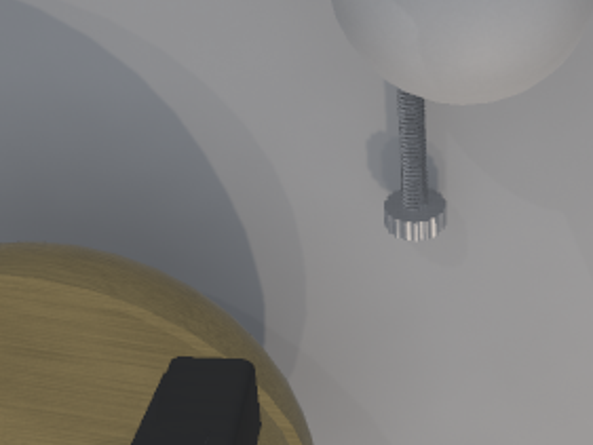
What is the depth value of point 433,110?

11.8 inches

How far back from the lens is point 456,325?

13.2 inches

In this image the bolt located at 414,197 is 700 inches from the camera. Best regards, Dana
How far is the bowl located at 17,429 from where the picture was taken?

14.9 inches

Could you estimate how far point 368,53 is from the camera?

9.6 inches

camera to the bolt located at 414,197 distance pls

That 700 inches doesn't fit this picture. I'd estimate 11.9 inches.

